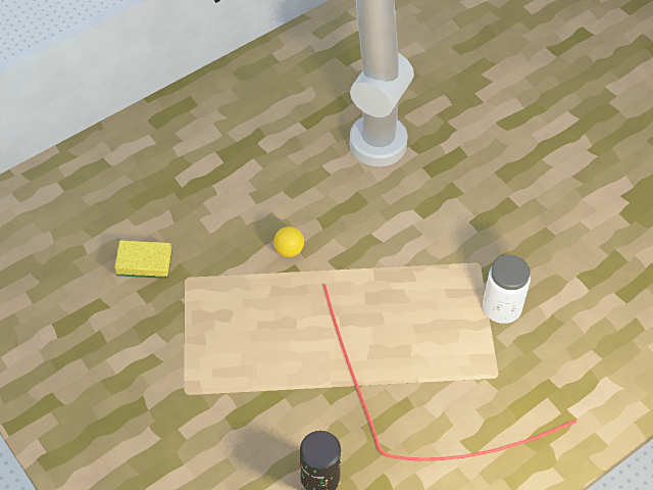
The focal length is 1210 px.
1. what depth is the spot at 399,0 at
Approximately 2.66 m.
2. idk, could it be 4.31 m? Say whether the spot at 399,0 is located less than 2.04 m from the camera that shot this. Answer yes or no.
No.
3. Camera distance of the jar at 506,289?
Approximately 2.1 m.
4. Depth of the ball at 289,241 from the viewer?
Approximately 2.23 m.
